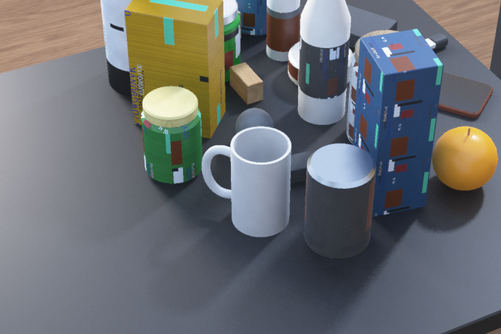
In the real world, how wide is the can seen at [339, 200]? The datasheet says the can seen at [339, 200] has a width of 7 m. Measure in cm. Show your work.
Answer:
7 m can't be right, so I'll go by the picture.
Depth ≈ 125.4 cm
Edges: (306, 199), (373, 202)
Size in the image = √((373 - 306)² + (202 - 199)²) = 67 px
Focal length ≈ 1170 px
True size = depth × size in the image / focal length = 125.4 × 67 / 1170 = 7.2 cm
